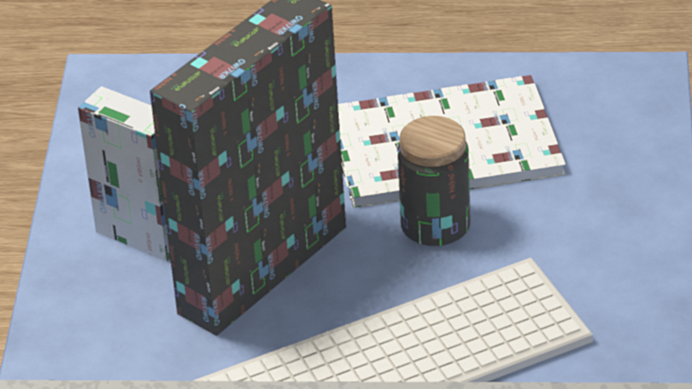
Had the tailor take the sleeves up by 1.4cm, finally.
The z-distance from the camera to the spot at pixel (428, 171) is 274cm.
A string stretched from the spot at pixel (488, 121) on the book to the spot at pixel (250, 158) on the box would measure 39cm.
